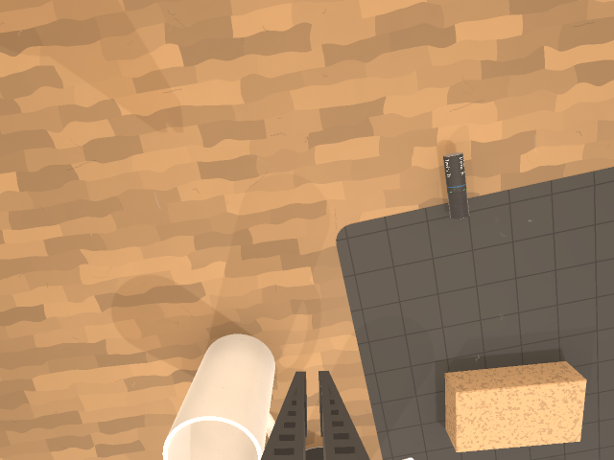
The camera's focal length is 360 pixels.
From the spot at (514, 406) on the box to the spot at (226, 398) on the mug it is 24.7cm.
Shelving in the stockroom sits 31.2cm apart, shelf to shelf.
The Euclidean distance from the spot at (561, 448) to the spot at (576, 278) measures 18.3cm.
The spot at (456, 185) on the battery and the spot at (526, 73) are 9.6cm apart.
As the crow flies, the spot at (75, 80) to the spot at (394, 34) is 23.9cm.
